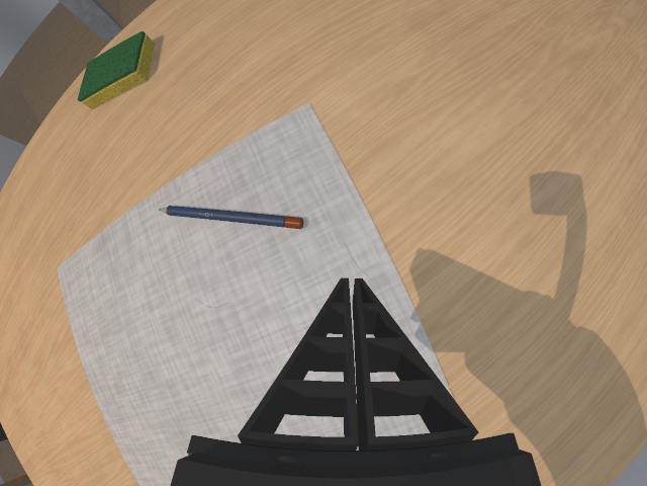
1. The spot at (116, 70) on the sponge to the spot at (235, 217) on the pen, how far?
~214 mm
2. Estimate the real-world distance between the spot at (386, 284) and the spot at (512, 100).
~174 mm
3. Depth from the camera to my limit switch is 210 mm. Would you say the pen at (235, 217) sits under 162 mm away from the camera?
no
